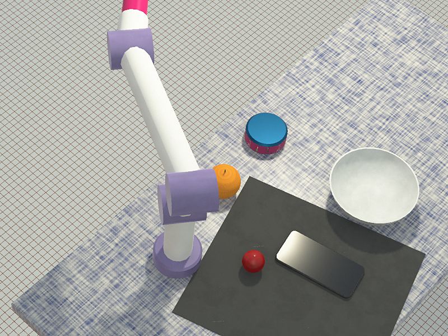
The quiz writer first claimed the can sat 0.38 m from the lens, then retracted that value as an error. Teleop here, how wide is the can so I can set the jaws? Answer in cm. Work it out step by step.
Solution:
Depth ≈ 219.0 cm
Endpoints: (245, 130), (286, 136)
Size in pixels = √((286 - 245)² + (136 - 130)²) = 41 px
Focal length ≈ 1090 px
Actual size = depth × size in pixels / focal length = 219.0 × 41 / 1090 = 8.2 cm
